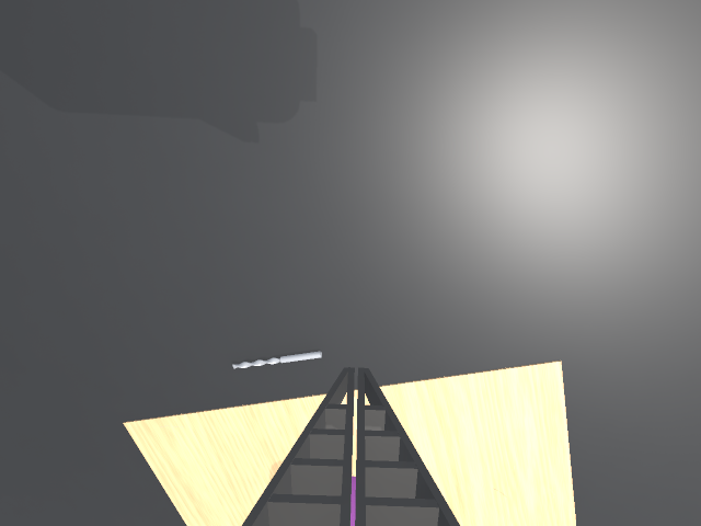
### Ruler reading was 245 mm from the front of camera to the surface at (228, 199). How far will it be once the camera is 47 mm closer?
198 mm

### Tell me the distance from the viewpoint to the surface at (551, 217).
About 231 mm

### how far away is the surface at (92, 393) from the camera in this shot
About 321 mm

